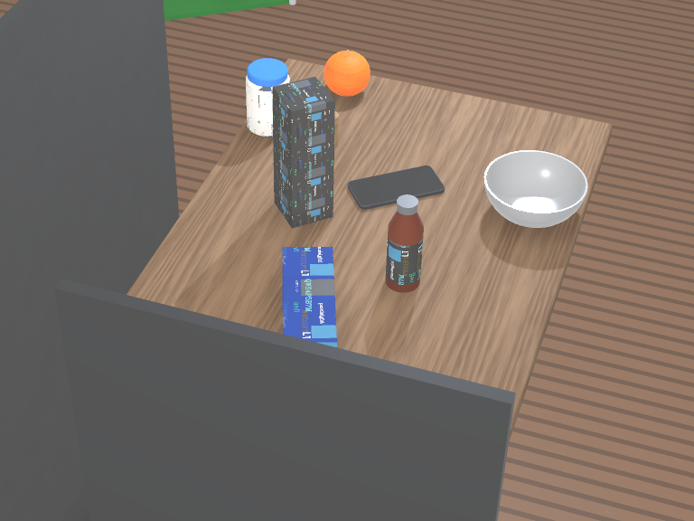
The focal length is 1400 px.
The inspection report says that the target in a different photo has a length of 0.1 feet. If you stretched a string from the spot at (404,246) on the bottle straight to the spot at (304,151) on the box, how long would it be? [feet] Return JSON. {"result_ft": 0.7}
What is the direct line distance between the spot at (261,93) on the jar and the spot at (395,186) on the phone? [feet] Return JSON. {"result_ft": 0.9}
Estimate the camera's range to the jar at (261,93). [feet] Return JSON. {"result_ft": 7.4}
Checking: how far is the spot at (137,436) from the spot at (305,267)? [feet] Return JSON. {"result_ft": 1.1}
